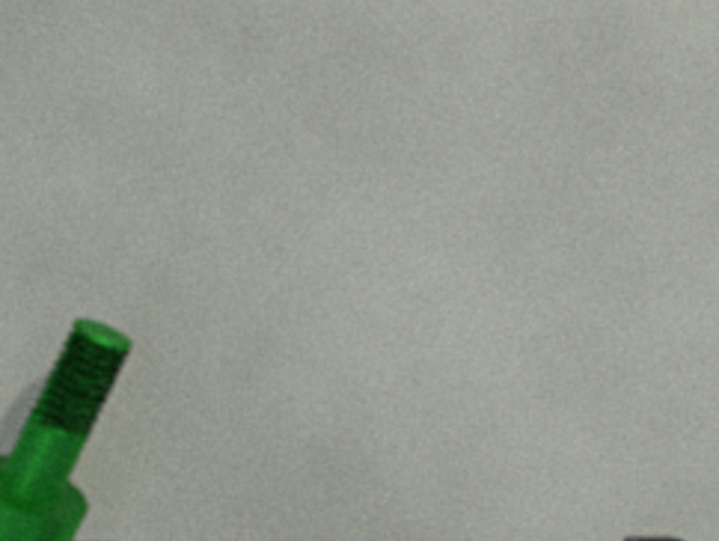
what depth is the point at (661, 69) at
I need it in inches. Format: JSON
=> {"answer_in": 7.4}
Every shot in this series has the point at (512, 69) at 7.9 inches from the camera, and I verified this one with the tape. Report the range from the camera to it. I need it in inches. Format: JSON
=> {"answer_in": 7.9}
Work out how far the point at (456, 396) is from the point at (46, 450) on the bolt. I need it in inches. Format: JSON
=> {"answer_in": 3}
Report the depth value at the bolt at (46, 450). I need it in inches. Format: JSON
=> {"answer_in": 7.9}
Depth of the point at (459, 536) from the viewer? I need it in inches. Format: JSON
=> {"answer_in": 8.1}
